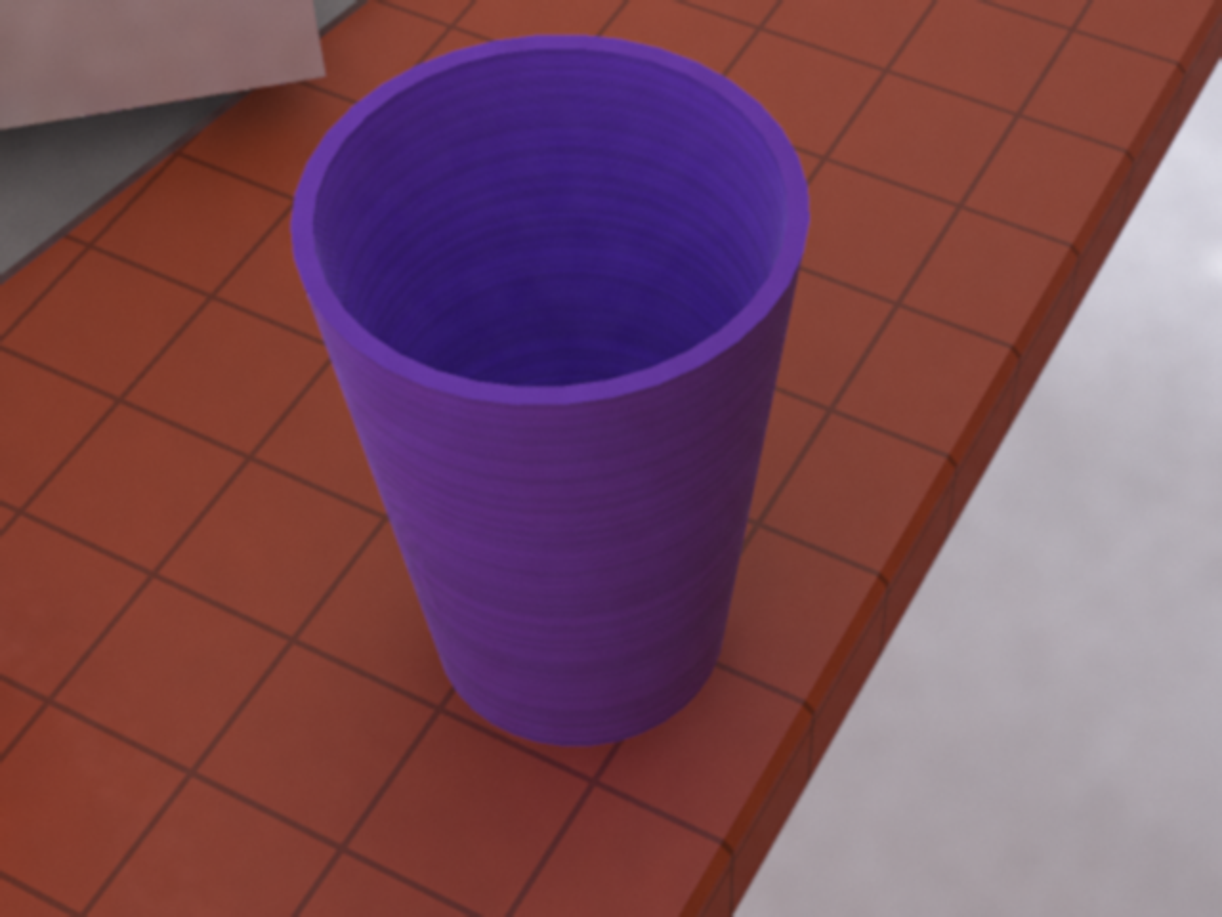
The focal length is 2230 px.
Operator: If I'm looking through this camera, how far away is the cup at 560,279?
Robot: That's 0.364 meters.
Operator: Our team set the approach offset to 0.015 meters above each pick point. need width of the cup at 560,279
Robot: Probably around 0.066 meters.
